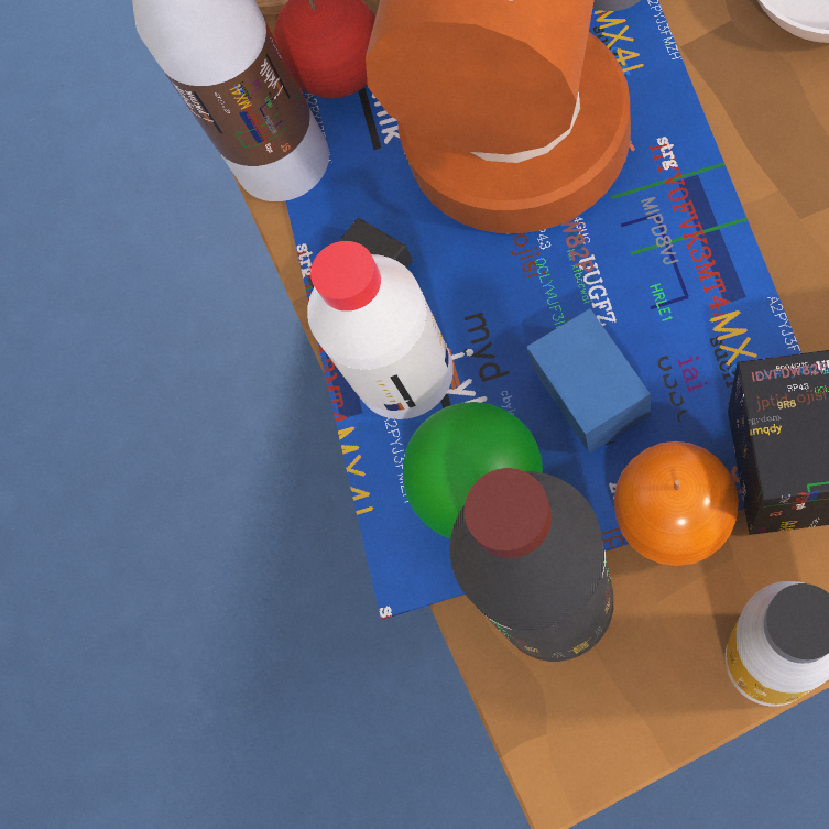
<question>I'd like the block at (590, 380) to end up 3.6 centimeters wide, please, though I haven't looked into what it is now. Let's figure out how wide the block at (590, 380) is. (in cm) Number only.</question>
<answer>4.3</answer>
